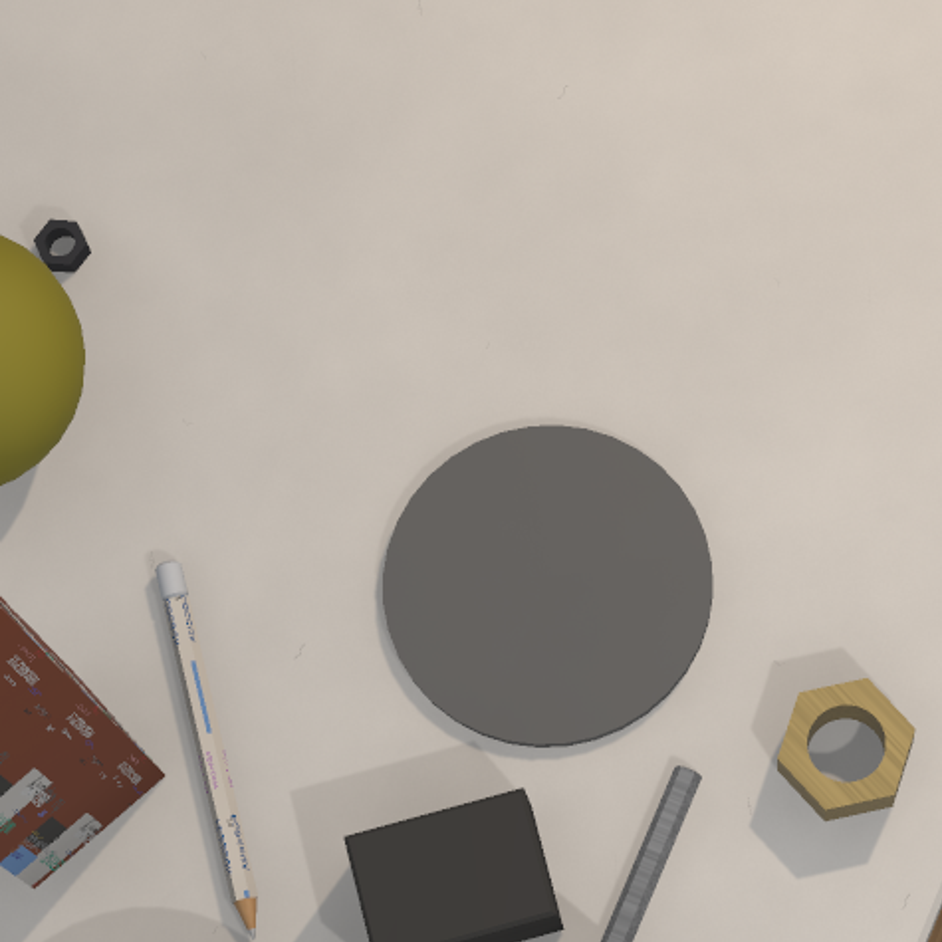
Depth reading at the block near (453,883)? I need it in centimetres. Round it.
about 81 cm
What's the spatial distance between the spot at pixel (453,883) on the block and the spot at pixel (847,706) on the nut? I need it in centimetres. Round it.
about 11 cm
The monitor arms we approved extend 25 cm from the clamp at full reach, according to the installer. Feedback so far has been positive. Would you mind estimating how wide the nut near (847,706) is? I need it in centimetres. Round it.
about 3 cm
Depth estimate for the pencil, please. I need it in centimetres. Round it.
about 84 cm
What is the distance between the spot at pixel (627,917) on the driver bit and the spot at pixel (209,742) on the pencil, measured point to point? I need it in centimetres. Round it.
about 12 cm
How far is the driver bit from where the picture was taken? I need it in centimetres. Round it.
about 83 cm
